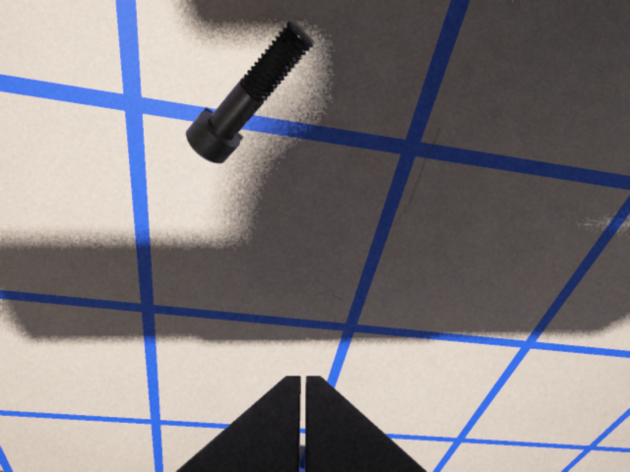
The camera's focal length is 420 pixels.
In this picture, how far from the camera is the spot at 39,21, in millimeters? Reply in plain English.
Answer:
In camera coordinates, the spot at 39,21 has a depth of 73 millimetres.
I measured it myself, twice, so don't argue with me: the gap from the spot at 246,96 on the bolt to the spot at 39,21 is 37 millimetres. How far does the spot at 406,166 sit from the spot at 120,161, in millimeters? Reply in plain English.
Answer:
Measured point to point, the spot at 120,161 and the spot at 406,166 are 60 millimetres apart.
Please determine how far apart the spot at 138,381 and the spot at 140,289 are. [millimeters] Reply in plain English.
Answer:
As the crow flies, the spot at 138,381 to the spot at 140,289 is 40 millimetres.
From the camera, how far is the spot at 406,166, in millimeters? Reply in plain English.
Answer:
The scene depth at the spot at 406,166 is 90 millimetres.
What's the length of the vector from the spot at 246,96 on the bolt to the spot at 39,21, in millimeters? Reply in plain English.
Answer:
The direct distance between the spot at 246,96 on the bolt and the spot at 39,21 works out to 37 millimetres.
